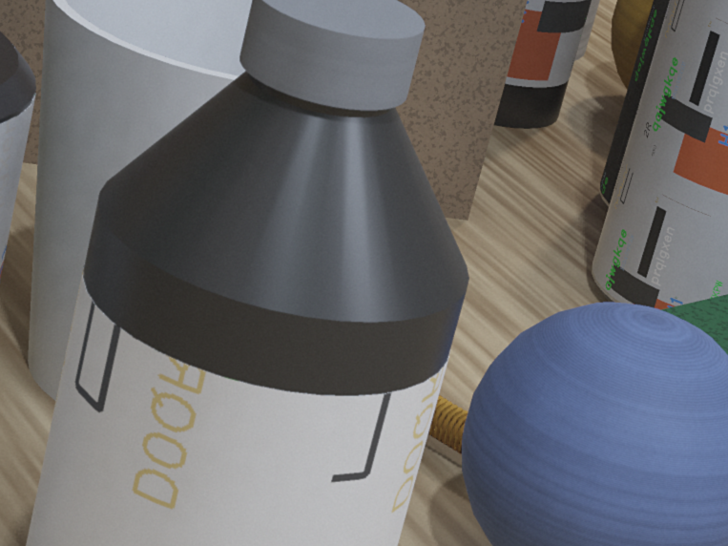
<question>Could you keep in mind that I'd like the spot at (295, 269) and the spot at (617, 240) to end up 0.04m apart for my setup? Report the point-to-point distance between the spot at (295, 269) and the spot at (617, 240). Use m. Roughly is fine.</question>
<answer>Around 0.31m.</answer>
